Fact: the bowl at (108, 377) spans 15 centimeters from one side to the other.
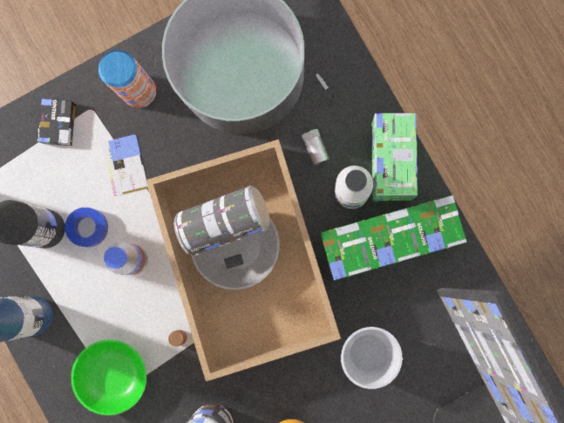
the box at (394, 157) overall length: 17.5 centimeters.
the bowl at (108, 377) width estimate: 15 centimeters.
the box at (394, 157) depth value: 157.2 centimeters.
